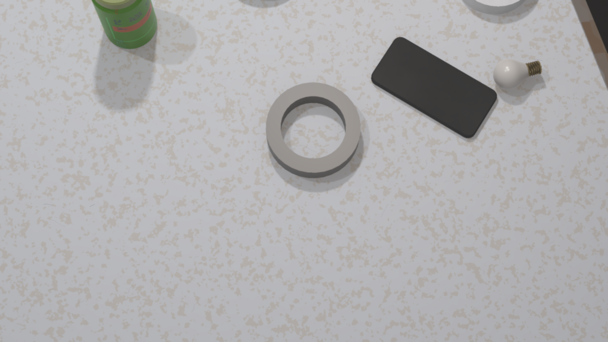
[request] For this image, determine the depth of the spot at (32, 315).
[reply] 126 cm.
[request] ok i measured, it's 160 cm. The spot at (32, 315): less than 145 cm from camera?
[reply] No.
